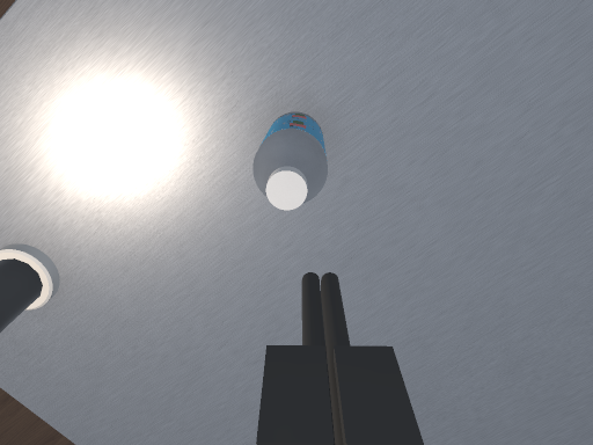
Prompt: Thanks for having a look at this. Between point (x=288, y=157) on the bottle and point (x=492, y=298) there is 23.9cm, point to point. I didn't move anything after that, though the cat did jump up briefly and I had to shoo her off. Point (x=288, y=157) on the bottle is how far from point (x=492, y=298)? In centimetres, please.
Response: Based on your figure, 23.9cm.

